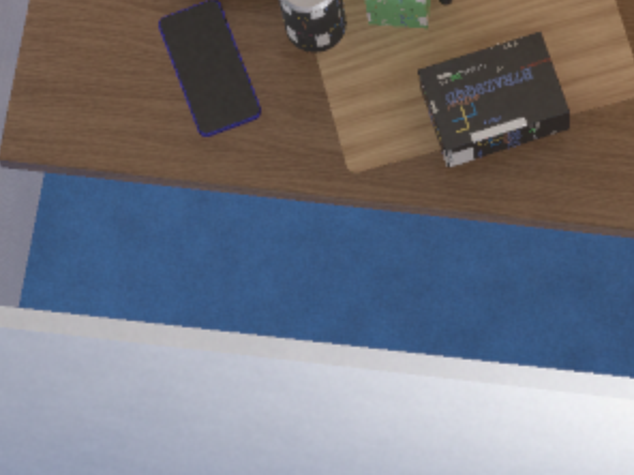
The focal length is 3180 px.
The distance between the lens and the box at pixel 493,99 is 3.33 meters.
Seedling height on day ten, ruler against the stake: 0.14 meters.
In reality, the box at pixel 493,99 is 0.14 meters wide.
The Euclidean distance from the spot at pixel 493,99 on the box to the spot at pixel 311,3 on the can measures 0.22 meters.
